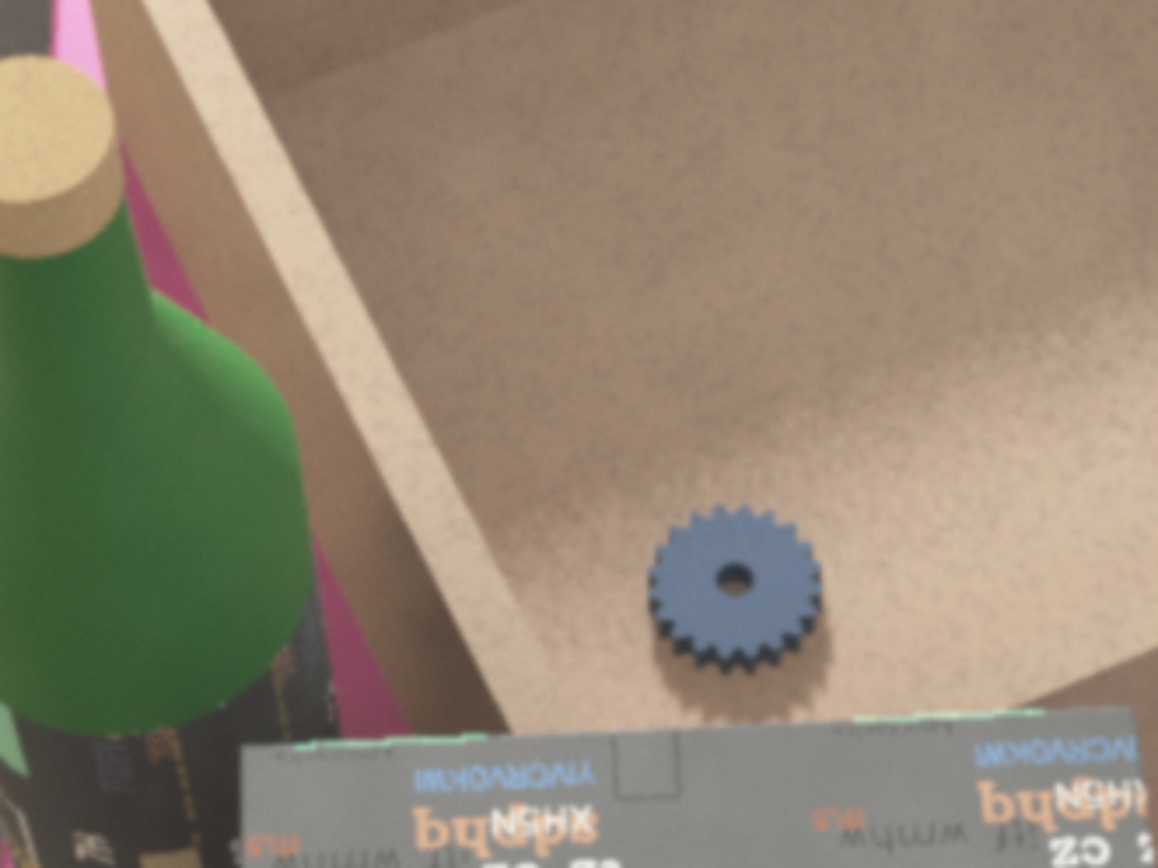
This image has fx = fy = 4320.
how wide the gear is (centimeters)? 4 cm.
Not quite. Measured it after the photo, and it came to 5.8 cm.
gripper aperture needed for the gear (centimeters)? 5.8 cm.
